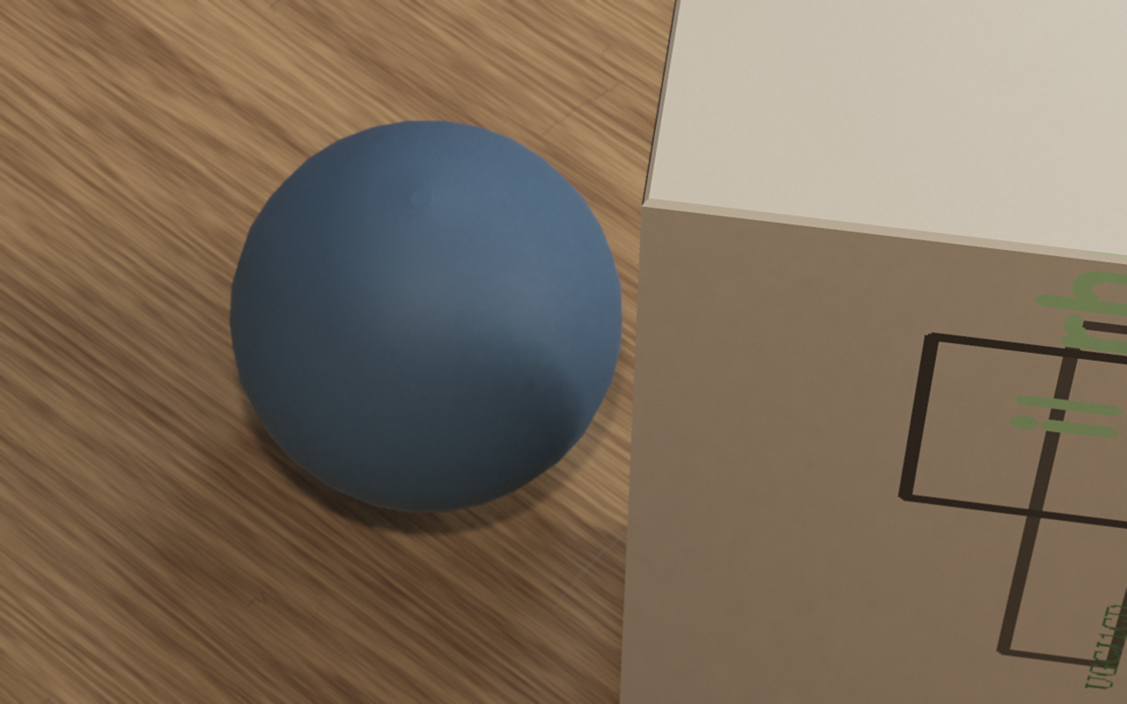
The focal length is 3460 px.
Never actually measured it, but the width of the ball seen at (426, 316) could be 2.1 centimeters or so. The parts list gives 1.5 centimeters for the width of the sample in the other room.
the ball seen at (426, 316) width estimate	6.5 centimeters
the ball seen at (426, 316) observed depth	55.4 centimeters
